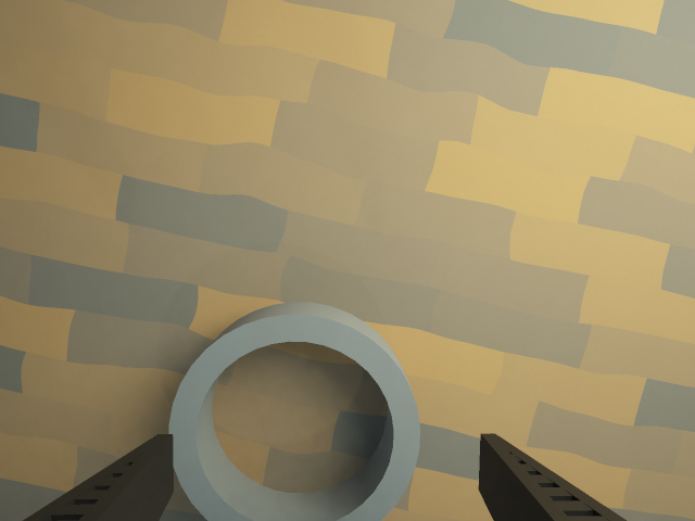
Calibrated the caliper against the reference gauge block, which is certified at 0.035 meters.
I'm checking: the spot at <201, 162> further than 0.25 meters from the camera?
no
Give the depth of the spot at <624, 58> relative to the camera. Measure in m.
0.197
